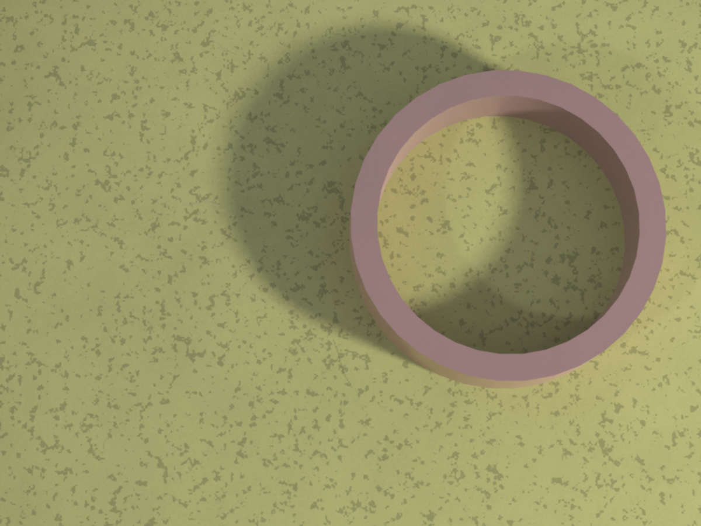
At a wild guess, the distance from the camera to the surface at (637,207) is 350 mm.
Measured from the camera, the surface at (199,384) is 506 mm away.
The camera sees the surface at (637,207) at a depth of 494 mm.
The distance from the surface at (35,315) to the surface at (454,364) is 127 mm.
